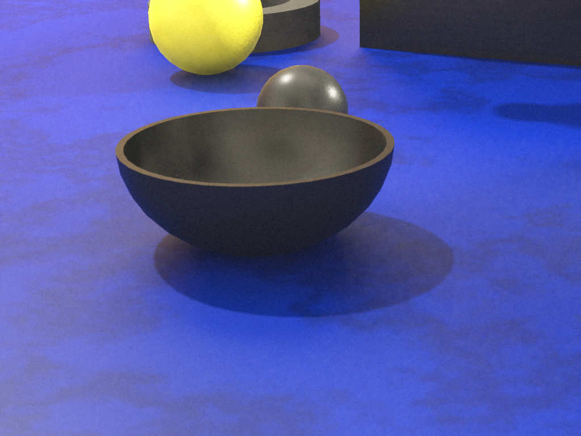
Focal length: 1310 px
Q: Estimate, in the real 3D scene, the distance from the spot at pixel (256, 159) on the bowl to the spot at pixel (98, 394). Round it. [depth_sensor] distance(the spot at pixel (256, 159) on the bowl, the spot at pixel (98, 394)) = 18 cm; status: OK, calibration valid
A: 18 cm
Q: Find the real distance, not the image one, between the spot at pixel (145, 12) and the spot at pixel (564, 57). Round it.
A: About 33 cm
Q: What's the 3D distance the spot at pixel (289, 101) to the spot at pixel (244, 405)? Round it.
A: About 23 cm
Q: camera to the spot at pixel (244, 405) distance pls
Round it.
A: About 38 cm
